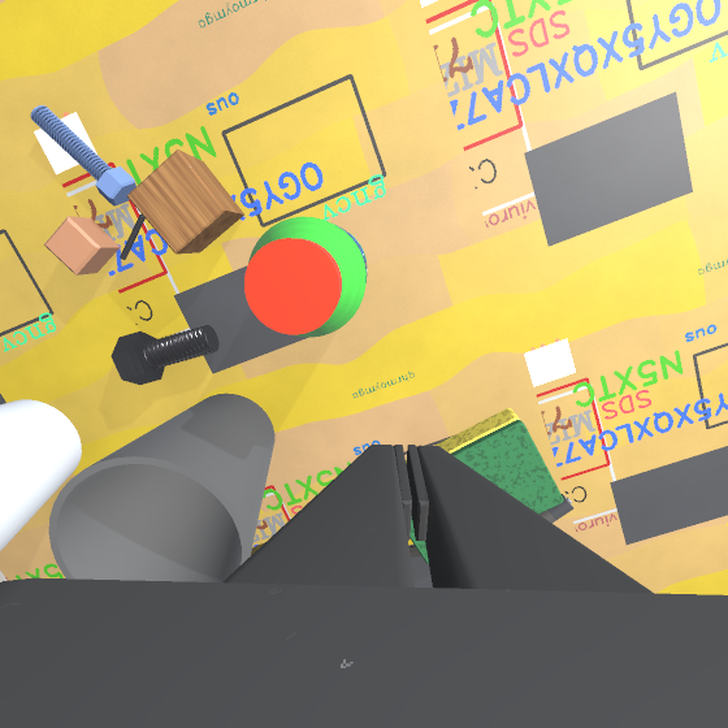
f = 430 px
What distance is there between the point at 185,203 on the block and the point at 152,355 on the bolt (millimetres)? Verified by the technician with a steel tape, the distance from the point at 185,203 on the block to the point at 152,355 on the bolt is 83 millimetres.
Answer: 83 mm
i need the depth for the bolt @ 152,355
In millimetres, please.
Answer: ~232 mm
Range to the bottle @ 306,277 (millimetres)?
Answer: ~134 mm
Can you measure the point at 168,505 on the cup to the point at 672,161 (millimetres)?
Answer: ~318 mm
